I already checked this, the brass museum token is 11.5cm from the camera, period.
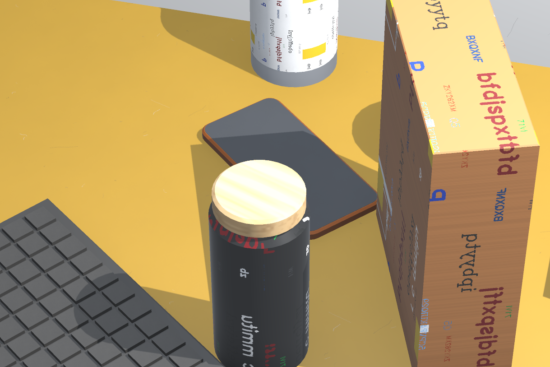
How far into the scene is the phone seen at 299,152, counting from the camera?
About 130.6cm

